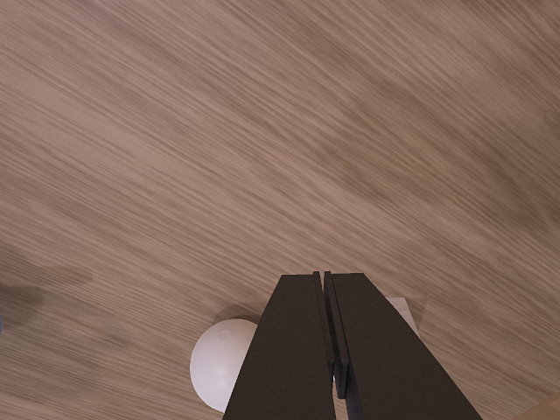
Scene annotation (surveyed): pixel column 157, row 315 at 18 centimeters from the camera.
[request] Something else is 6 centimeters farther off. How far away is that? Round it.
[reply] 24 centimeters
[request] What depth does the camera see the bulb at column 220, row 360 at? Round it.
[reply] about 15 centimeters
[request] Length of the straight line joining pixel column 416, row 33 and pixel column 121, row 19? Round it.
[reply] about 9 centimeters
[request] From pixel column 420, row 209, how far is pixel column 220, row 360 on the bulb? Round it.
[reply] about 10 centimeters
